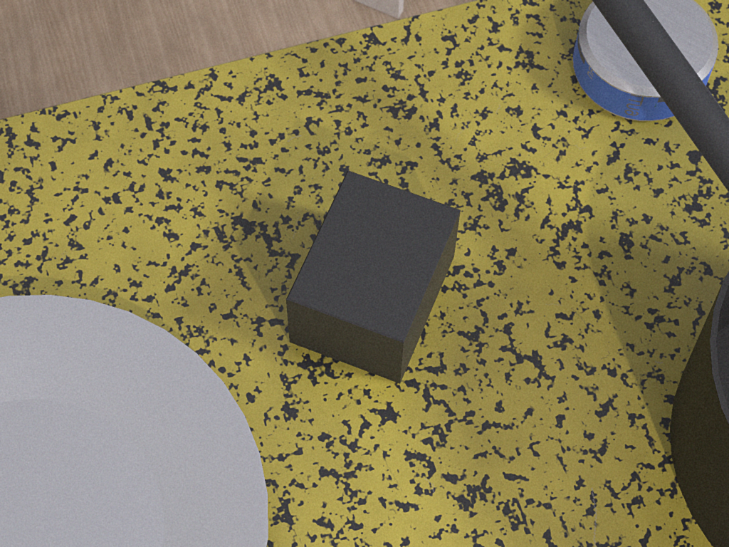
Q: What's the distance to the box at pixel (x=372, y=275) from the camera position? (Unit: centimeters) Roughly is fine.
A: 79 cm
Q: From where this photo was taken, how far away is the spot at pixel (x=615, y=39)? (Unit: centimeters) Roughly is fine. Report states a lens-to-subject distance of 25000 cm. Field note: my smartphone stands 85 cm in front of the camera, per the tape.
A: I think there's been a mix-up: it looks like 89 cm, not 25000 cm.
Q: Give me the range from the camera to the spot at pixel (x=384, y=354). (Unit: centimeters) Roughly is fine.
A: 80 cm
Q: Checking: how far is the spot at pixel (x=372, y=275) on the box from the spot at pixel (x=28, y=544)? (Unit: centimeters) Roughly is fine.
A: 23 cm
